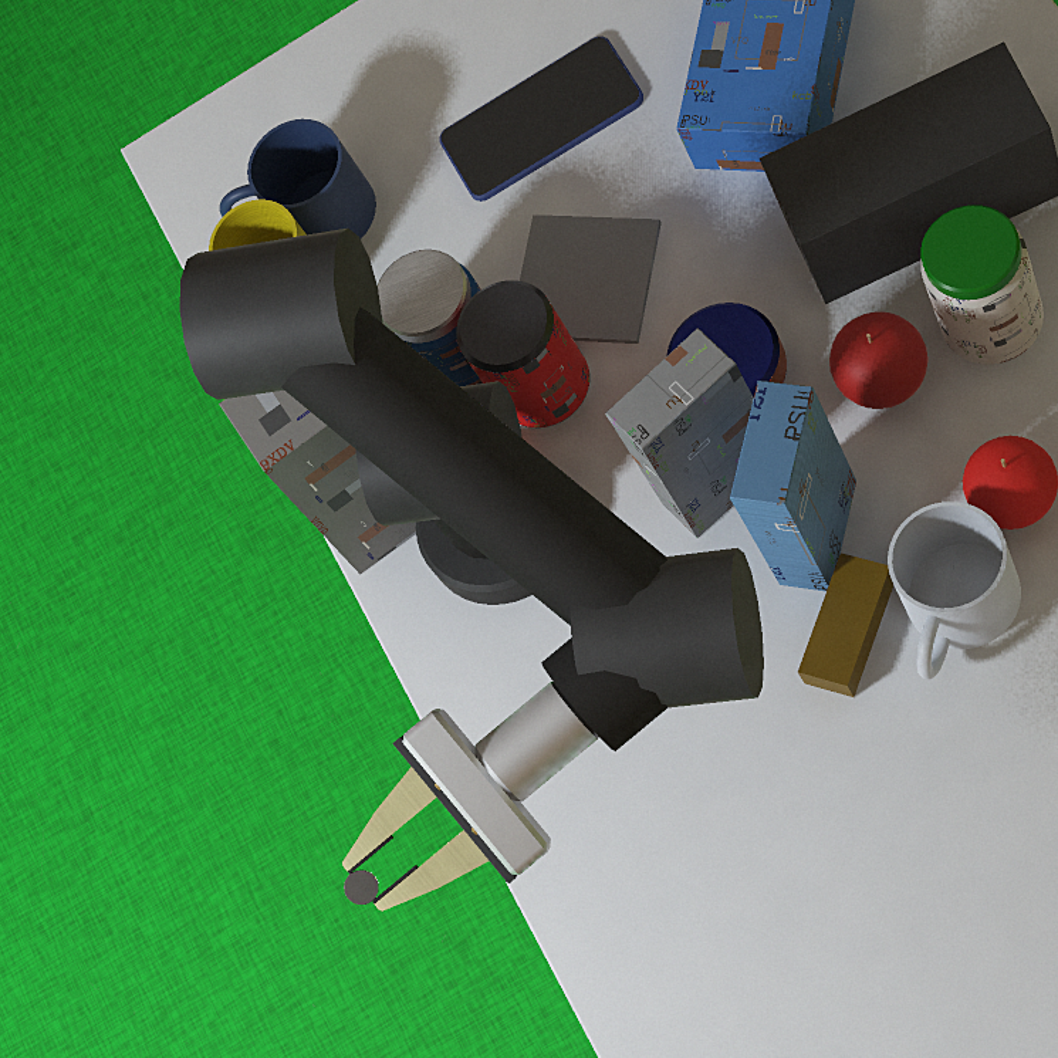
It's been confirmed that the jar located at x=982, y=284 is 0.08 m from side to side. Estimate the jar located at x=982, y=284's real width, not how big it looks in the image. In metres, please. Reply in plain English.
The physical width of the jar located at x=982, y=284 comes out to 0.08 m.

